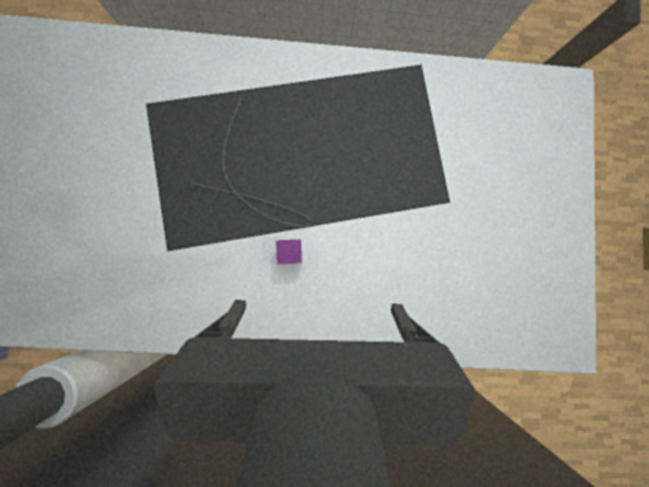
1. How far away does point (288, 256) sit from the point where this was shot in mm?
384
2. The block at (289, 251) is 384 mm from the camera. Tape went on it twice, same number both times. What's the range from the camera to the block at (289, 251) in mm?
384
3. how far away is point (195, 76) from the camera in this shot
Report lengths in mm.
433
